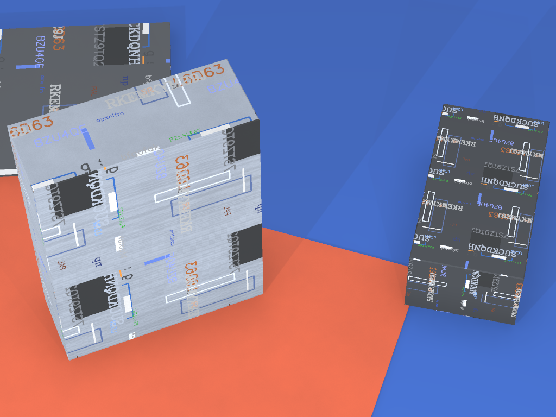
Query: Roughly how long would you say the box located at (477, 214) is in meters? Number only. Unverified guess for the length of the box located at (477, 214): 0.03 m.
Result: 0.18
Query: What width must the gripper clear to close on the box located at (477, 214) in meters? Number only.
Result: 0.09
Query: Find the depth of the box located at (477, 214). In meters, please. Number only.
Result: 1.25
